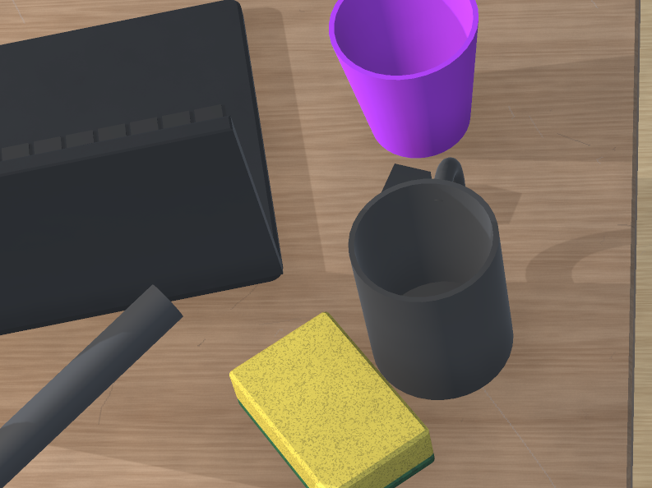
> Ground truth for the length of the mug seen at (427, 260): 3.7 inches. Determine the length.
3.7 inches
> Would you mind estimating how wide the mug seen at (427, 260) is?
about 2.3 inches
